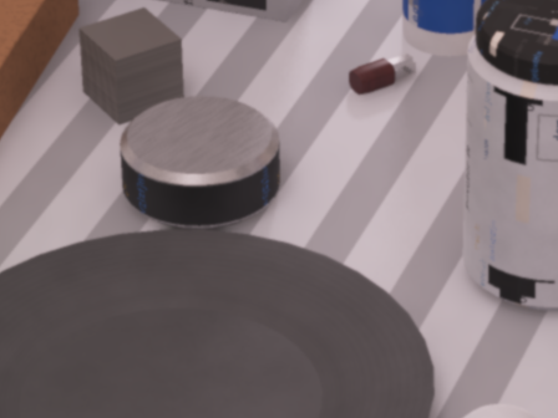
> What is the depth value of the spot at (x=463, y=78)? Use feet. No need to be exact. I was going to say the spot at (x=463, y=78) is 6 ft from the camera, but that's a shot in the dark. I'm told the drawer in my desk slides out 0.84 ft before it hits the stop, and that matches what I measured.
The depth is 5 ft.
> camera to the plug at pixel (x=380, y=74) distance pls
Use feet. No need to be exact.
Around 5 ft.
